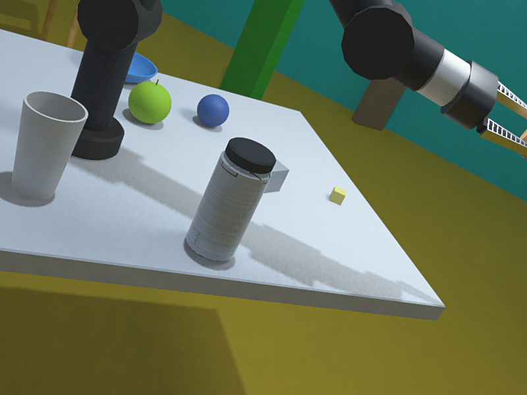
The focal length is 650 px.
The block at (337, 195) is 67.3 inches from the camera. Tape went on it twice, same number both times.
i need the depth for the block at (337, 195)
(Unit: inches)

67.3

